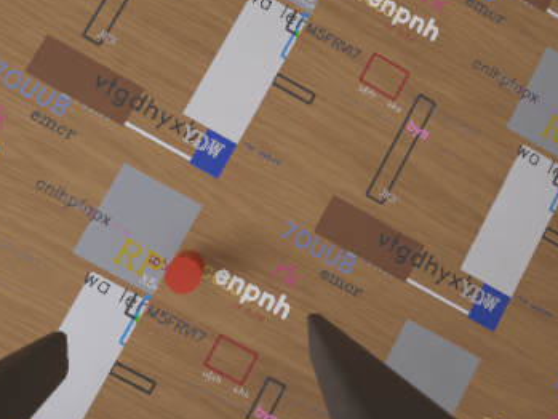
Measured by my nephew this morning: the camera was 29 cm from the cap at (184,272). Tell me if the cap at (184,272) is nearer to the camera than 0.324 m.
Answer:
yes
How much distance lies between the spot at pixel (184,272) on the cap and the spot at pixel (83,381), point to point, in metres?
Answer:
It comes to 0.117 m.
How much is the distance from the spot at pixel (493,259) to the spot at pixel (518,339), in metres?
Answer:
Straight line: 0.065 m.
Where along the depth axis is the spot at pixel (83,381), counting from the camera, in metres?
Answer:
That's 0.321 m.
